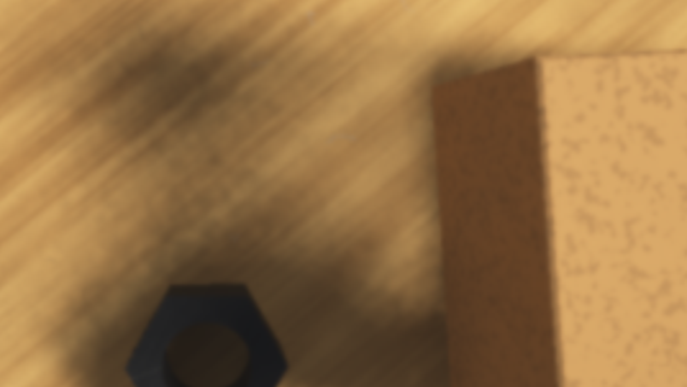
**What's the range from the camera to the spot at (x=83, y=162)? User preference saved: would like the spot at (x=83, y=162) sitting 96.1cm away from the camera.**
Approx. 19.9cm

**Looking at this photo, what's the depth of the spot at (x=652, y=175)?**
Approx. 14.6cm

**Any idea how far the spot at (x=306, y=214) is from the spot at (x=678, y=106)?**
Approx. 9.2cm

